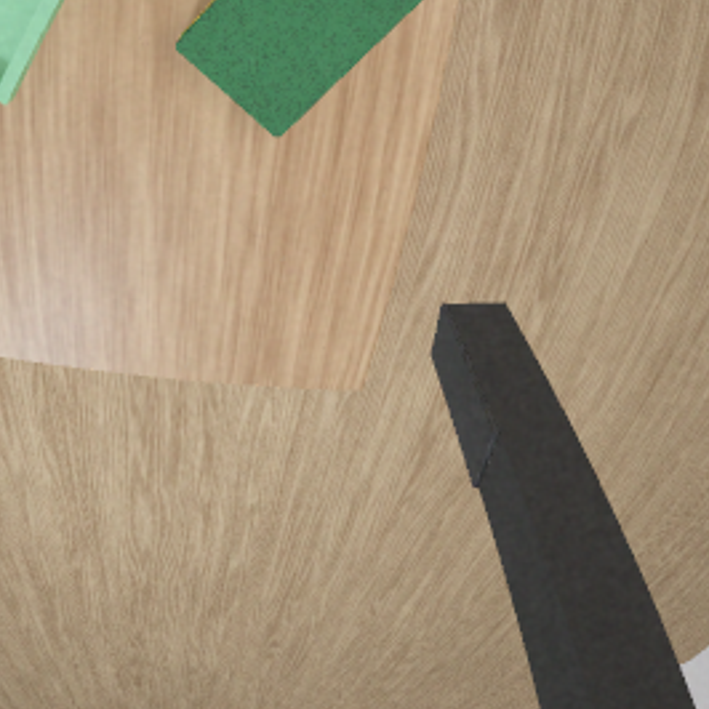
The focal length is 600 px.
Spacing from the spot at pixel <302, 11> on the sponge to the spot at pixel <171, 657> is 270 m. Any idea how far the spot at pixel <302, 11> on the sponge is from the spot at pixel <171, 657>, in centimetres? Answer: I think there's been a mix-up: it looks like 266.1 cm, not 270 m.
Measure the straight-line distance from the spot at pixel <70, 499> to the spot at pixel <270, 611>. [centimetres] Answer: Estimated: 90 cm.
